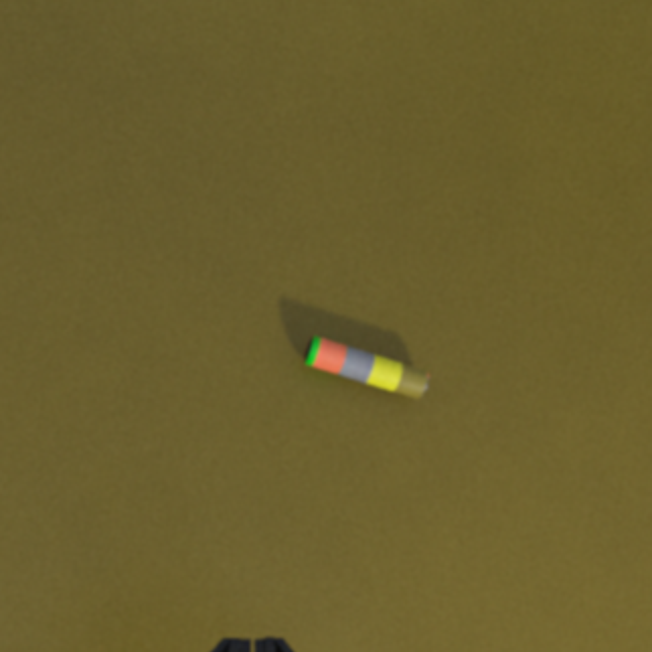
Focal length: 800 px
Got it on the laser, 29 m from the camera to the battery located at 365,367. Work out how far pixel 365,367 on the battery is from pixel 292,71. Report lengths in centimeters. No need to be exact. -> 13 cm
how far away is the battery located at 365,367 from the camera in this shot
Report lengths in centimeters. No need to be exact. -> Roughly 29 cm. The 29 m figure must have the wrong number or unit.
